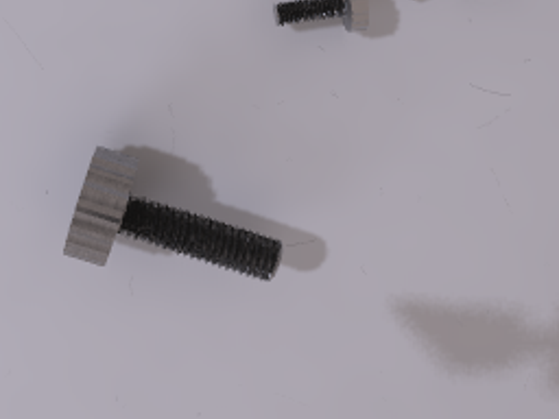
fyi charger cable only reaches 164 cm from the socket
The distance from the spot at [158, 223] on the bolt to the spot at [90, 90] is 5 cm.
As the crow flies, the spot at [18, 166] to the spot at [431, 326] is 18 cm.
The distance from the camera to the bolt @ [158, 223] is 22 cm.
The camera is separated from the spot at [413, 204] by 26 cm.
